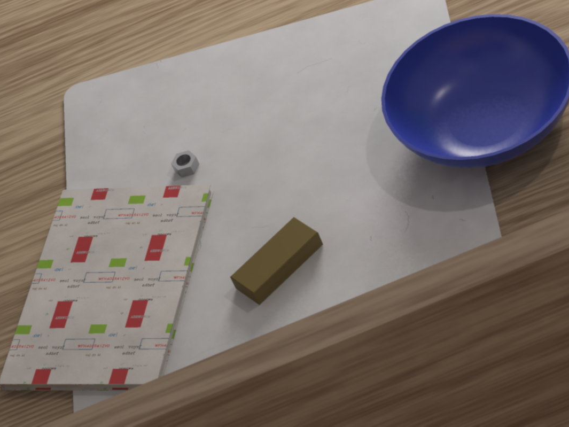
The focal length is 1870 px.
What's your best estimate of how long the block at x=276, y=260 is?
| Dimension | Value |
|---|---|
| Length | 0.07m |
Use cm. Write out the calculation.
Real span ≈ 7.0 cm (from the question)
No estimate is needed, so the answer is 7.0 cm.
